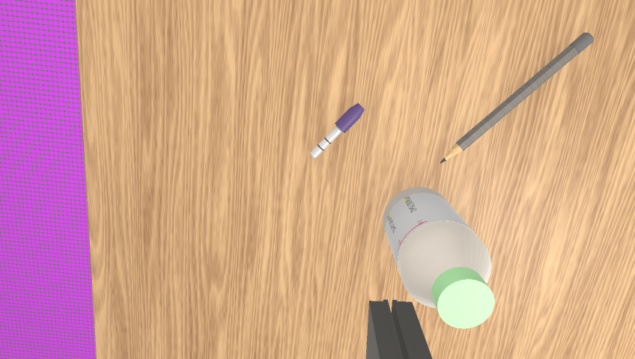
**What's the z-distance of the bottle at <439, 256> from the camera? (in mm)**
230 mm.

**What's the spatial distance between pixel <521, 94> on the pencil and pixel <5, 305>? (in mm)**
1463 mm.

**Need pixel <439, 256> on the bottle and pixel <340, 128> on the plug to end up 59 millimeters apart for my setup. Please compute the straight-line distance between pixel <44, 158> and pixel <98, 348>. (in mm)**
887 mm.

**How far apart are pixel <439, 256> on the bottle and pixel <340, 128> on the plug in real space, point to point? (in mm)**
119 mm.

